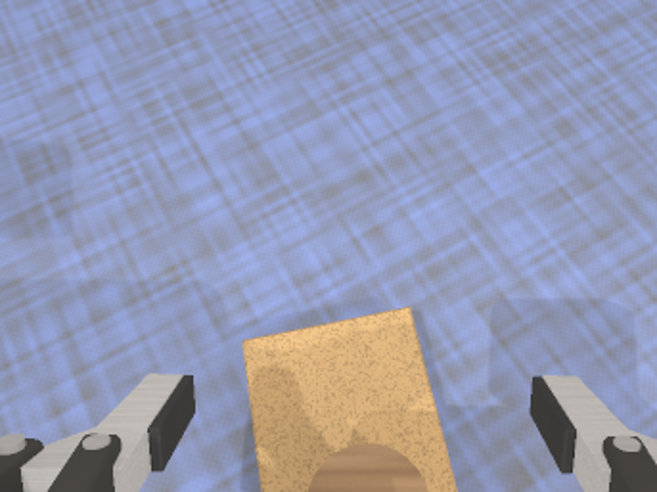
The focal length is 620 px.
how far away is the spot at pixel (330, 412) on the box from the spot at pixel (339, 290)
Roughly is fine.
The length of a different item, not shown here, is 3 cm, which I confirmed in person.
approx. 5 cm
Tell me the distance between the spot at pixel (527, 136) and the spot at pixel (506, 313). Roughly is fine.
approx. 8 cm
